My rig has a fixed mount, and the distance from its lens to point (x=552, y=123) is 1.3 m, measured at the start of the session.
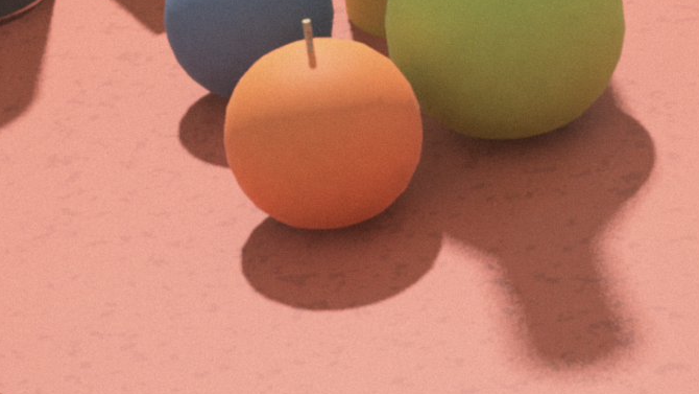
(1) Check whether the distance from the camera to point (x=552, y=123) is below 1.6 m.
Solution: Yep
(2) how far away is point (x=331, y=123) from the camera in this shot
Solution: 1.2 m
